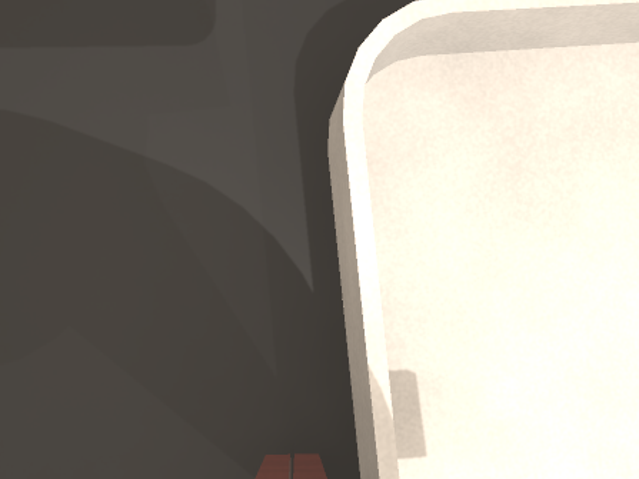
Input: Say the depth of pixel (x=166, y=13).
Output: Pixel (x=166, y=13) sits about 10.4 centimeters away.
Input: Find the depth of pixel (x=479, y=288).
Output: Roughly 10.2 centimeters from the viewpoint.
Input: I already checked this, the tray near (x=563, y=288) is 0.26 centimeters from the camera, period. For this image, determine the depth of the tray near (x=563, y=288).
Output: That 0.26 centimeters doesn't fit this picture. I'd estimate 10.4 centimeters.
